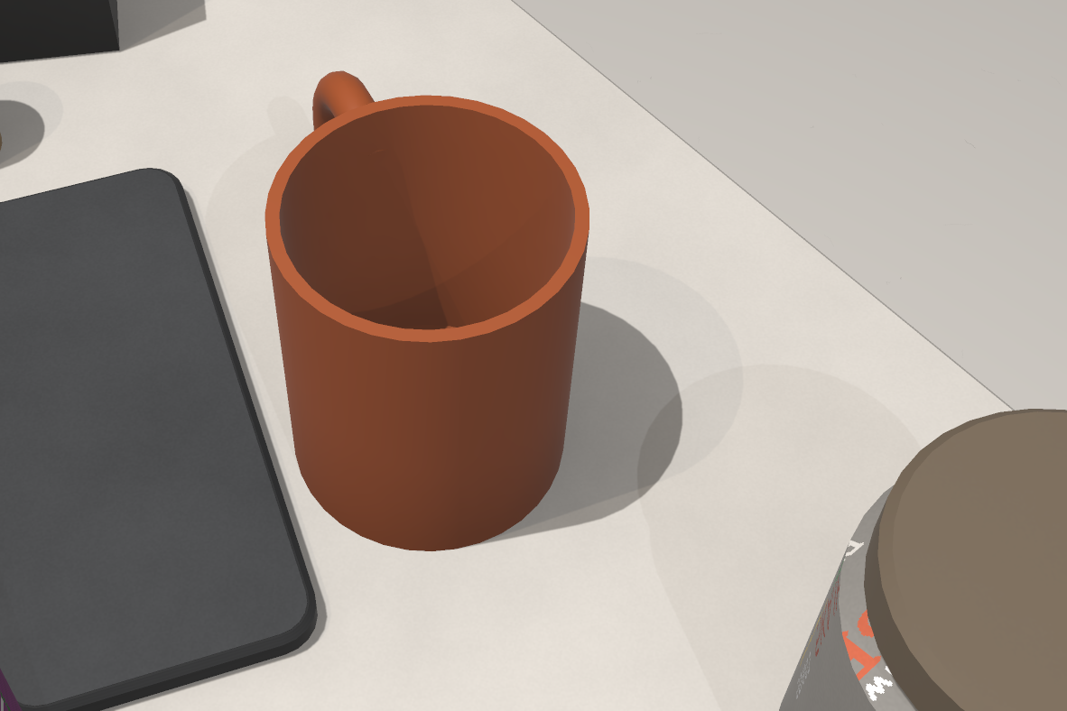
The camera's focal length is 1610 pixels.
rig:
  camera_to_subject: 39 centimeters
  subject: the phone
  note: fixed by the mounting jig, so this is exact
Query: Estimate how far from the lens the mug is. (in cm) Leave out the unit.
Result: 39.5
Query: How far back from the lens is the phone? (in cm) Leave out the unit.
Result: 39
